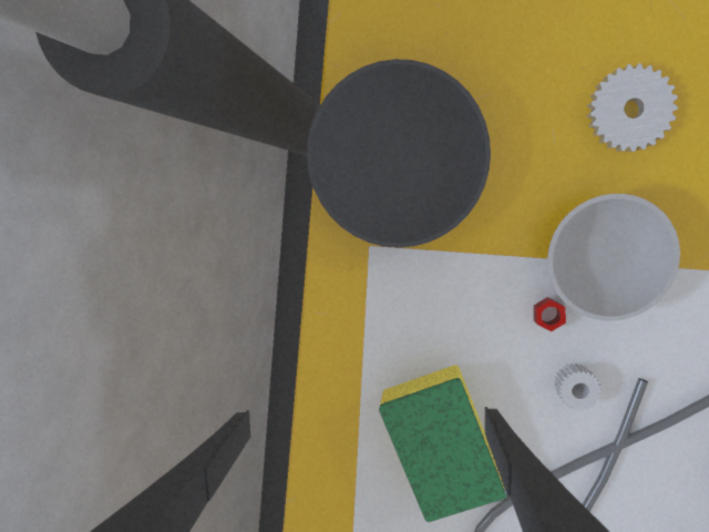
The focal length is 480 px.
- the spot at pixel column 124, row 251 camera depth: 23.5 inches
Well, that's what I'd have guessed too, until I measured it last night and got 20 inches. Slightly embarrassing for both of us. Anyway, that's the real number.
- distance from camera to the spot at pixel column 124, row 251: 20 inches
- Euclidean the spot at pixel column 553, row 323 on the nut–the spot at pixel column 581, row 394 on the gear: 1.8 inches
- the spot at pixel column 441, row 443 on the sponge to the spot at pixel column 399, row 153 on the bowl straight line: 6.5 inches
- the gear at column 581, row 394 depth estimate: 10.5 inches
